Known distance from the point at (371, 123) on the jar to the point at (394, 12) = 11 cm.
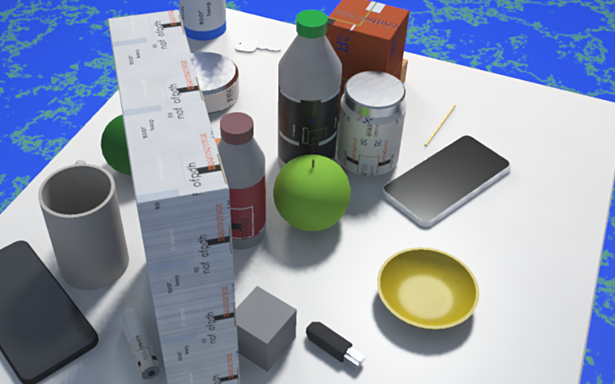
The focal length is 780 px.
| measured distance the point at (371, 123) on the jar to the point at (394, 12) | 11 cm |
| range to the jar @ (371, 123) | 62 cm |
